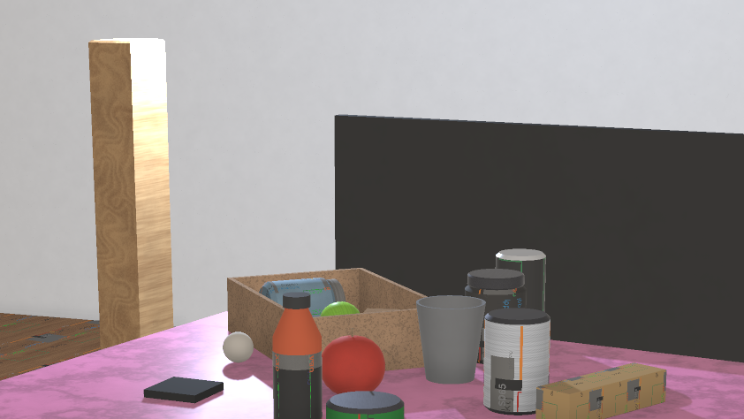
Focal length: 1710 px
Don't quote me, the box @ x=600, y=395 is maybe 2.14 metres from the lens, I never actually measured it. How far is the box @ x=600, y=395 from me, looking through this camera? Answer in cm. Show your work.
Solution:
Real size ~ 5.5 cm
Opposite edges: (595, 372), (606, 417)
Size in the image = sqrt((606 - 595)**2 + (417 - 372)**2) = 46 px
Depth = focal length * real size / size in the image = 1710 * 5.5 / 46 = 204.5 cm
